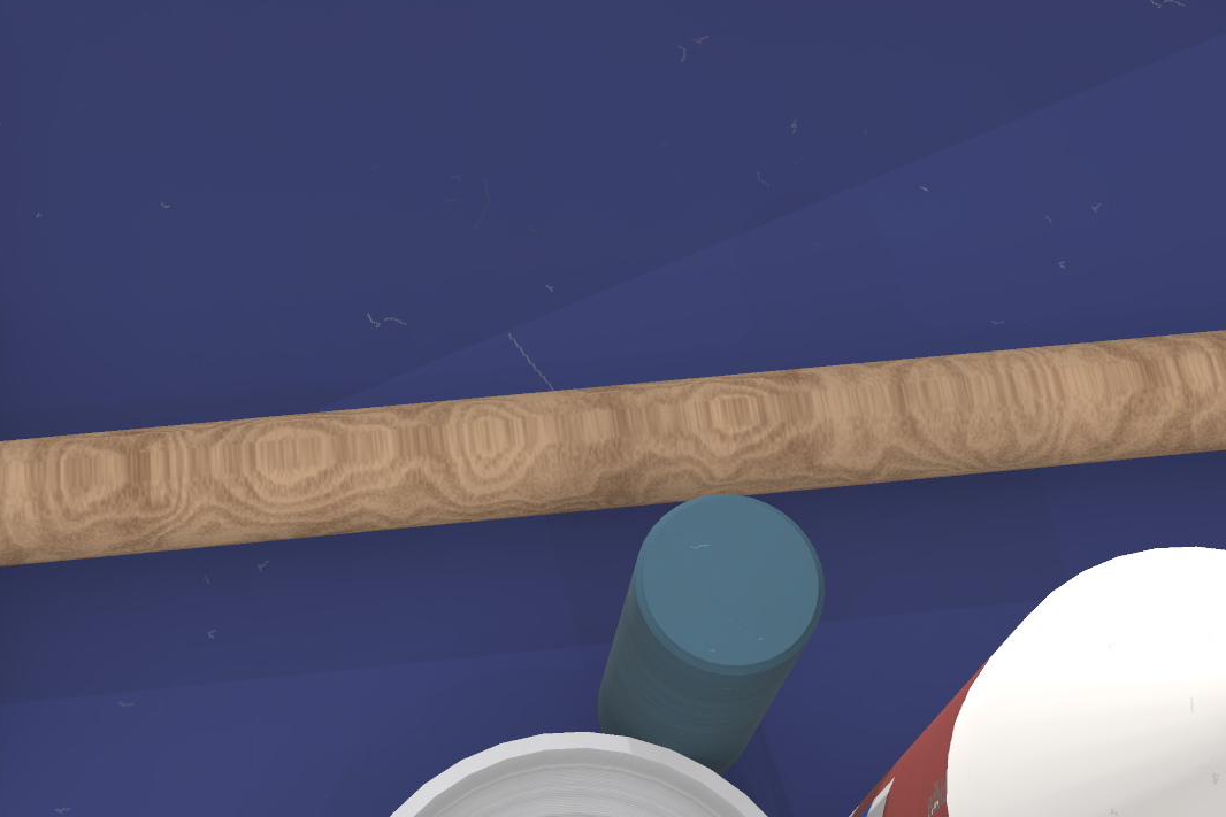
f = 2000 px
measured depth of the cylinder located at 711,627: 32.4 cm
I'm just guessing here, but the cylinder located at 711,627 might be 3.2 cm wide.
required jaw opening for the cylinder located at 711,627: 2.9 cm
